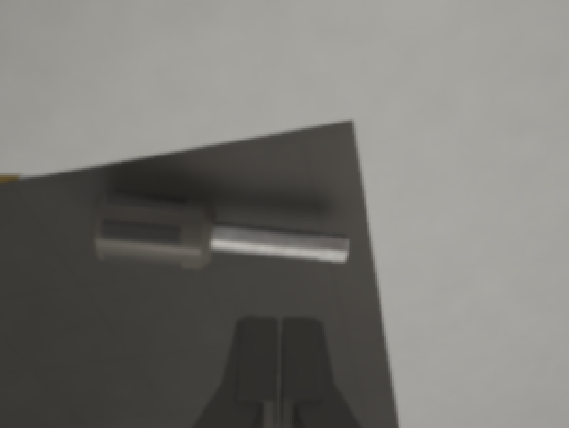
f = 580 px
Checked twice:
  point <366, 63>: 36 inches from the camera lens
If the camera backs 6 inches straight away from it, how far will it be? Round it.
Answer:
42 inches
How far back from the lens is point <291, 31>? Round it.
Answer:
35 inches
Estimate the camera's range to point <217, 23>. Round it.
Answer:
35 inches
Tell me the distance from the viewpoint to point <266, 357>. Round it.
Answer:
4 inches
